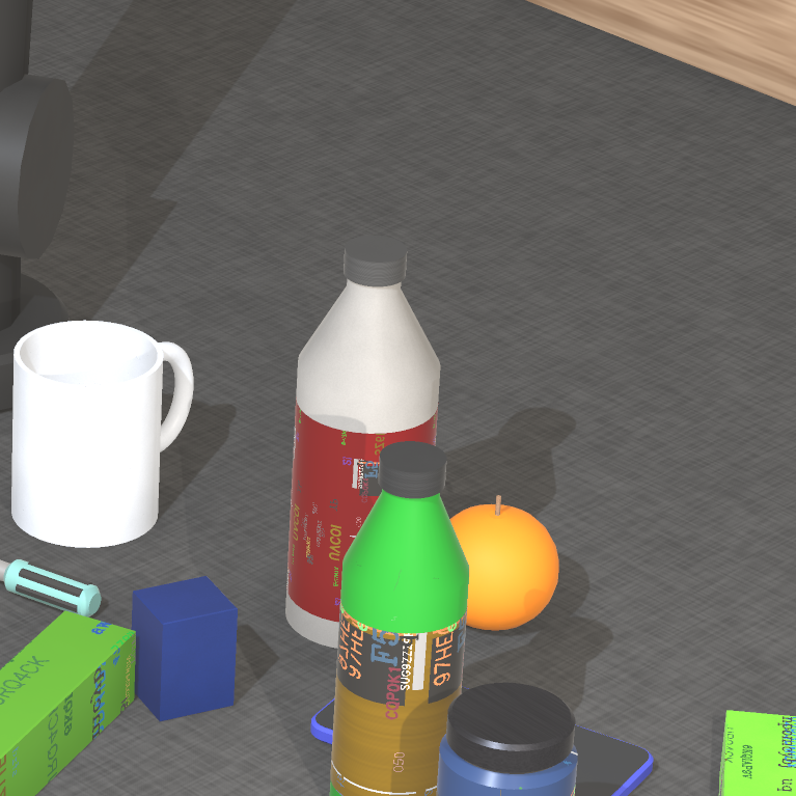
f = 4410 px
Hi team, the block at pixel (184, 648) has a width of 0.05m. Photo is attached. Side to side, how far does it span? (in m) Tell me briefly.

0.05m

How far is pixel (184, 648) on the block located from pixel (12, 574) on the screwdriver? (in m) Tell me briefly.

Straight line: 0.15m.

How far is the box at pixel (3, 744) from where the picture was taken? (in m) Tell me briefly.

It's 2.1m away.

